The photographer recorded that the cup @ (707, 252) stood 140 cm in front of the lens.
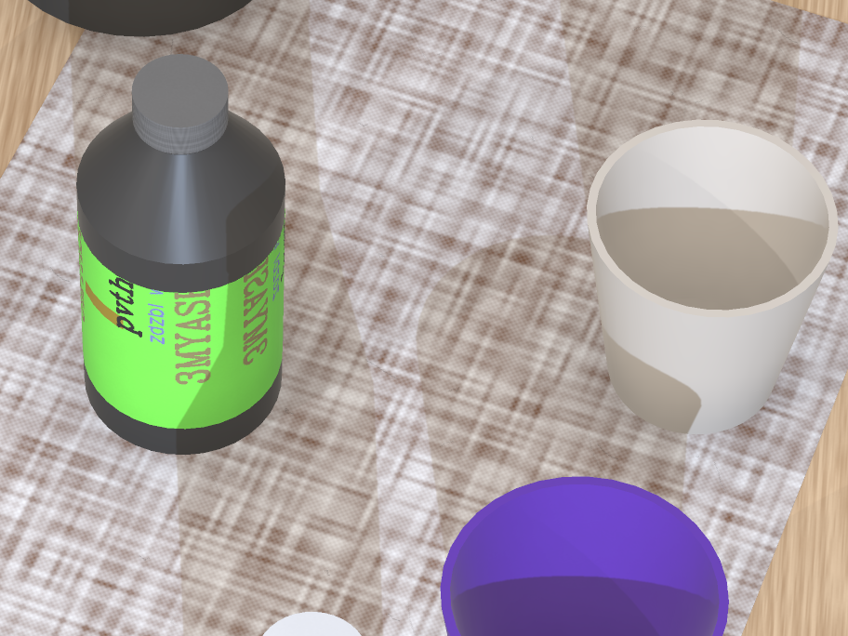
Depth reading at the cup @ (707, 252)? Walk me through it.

Distance = 140.0 cm (as stated)
So the depth is 140.0 cm.
